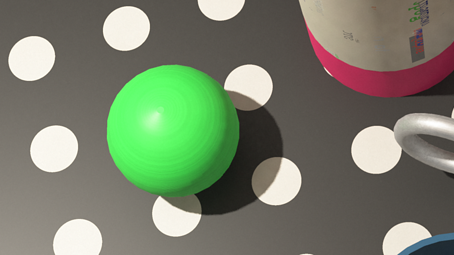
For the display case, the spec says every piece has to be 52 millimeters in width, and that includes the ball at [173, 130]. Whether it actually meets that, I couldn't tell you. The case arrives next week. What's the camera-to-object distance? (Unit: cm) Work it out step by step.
True span ≈ 6.5 cm
Opposite edges: (107, 131), (238, 131)
Apparent span = 238 − 107 = 131 px
Focal length ≈ 1580 px
Depth = focal length × true span / apparent span = 1580 × 6.5 / 131 = 78.4 cm
